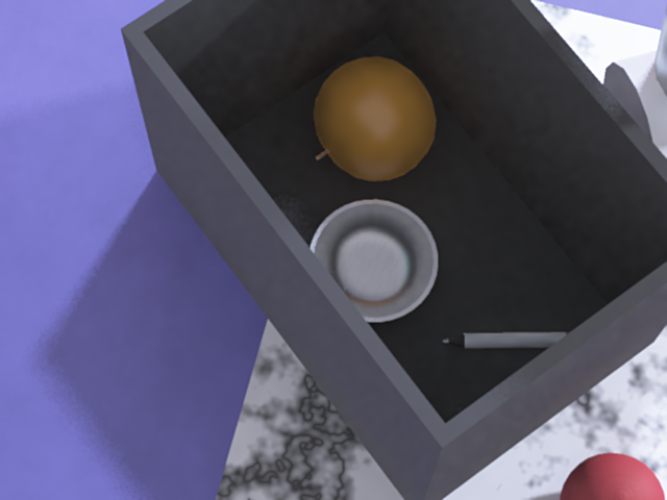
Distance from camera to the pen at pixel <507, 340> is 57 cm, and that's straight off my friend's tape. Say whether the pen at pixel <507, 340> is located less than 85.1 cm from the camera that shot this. Yes.
